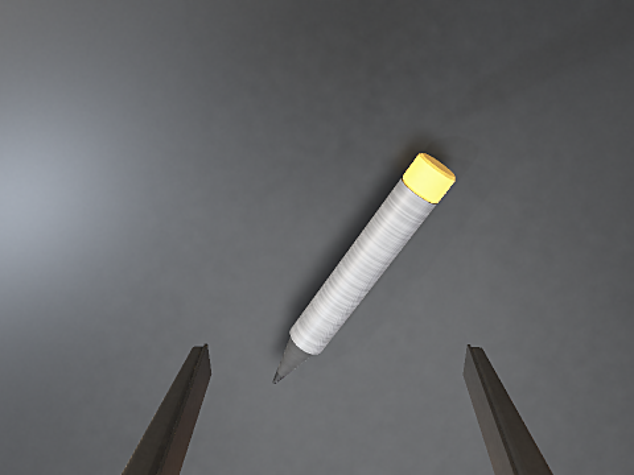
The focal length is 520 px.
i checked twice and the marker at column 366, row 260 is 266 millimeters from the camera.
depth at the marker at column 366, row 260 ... 266 millimeters
